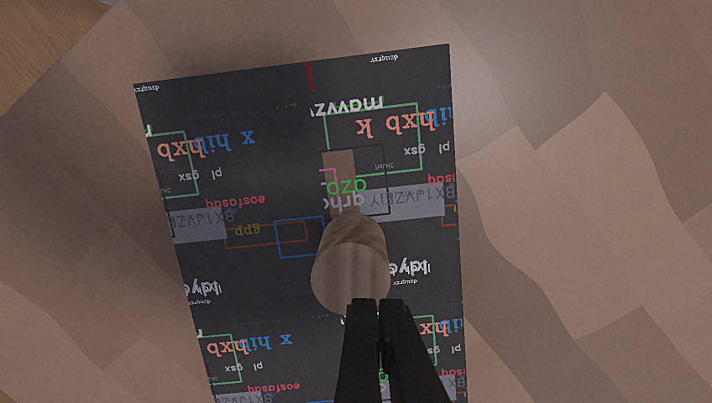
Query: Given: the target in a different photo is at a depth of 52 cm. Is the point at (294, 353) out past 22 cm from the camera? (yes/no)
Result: no
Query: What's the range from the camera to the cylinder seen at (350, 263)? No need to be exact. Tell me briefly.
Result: Maybe 13 cm.
